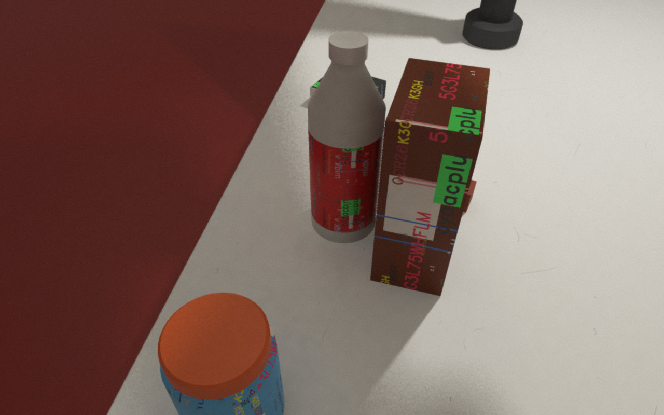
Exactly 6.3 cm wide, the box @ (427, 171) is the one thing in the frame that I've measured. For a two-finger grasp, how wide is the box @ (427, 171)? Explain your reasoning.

Real size = 6.3 cm (as stated)
Answer: 6.3 cm
